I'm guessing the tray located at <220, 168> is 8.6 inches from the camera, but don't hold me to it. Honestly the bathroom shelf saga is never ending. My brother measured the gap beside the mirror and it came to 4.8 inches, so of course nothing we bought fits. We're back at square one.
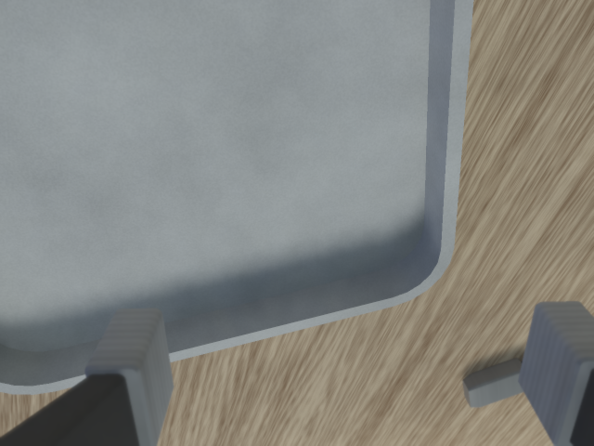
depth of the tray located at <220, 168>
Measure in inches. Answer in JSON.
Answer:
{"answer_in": 7.1}
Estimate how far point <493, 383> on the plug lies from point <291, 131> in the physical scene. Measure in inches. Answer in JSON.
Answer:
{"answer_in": 8}
